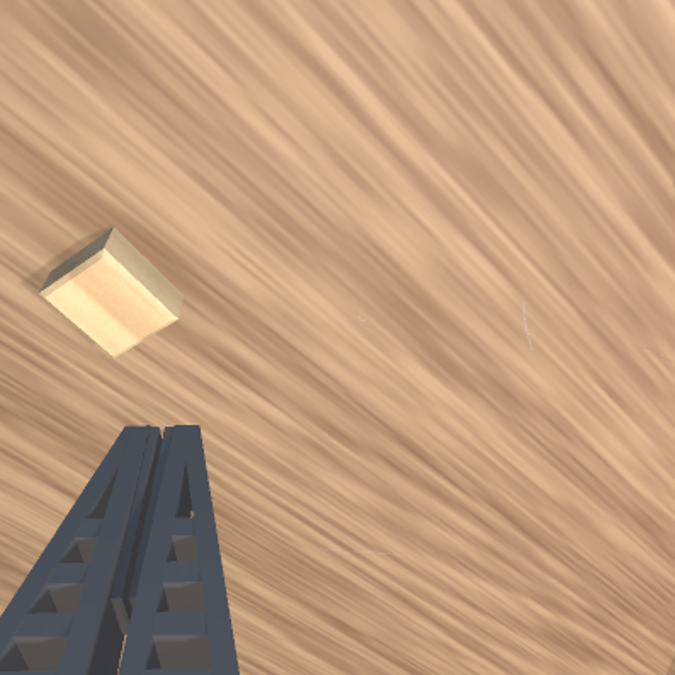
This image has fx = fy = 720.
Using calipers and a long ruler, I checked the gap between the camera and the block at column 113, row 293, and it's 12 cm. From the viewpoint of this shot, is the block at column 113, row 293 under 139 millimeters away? Yes
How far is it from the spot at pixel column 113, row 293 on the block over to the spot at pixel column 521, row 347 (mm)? As the crow flies, the spot at pixel column 113, row 293 on the block to the spot at pixel column 521, row 347 is 76 millimeters.
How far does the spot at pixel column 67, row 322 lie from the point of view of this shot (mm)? The distance between the lens and the spot at pixel column 67, row 322 is 135 millimeters.
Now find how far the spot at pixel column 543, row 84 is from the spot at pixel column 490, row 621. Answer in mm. A string stretched from the spot at pixel column 490, row 621 to the spot at pixel column 543, row 84 would measure 149 millimeters.
